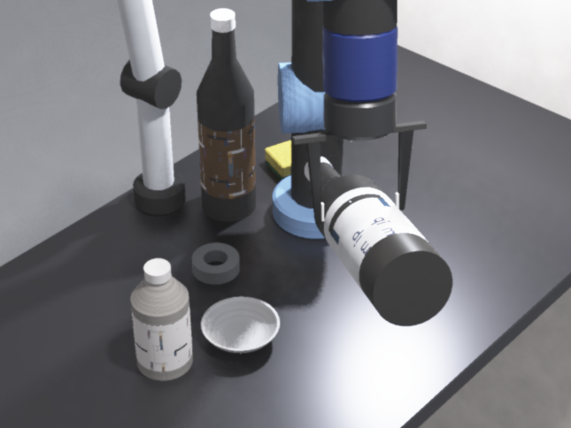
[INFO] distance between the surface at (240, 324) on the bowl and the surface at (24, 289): 0.289 metres
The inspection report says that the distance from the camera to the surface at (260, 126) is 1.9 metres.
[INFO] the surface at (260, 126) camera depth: 1.9 metres
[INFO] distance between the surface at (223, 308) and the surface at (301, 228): 0.19 metres
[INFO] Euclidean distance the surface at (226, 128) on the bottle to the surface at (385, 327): 0.34 metres
